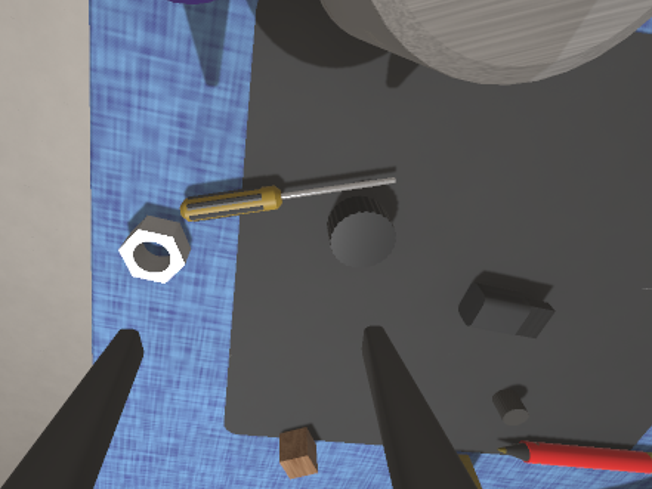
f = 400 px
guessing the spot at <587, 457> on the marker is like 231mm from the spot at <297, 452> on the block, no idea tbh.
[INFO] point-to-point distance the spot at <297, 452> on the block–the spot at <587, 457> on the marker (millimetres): 230
